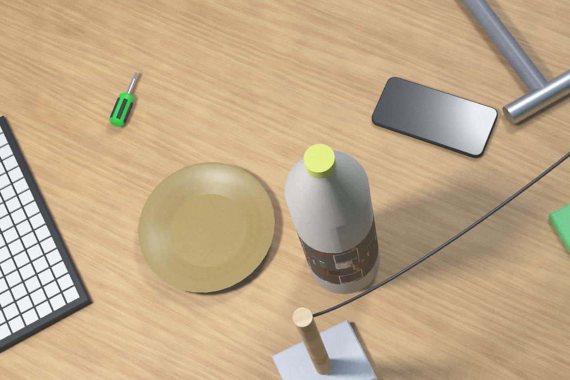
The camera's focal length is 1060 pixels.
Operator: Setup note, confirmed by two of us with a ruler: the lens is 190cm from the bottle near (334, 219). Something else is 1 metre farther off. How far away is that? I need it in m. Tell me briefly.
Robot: It works out to 2.9 metres.
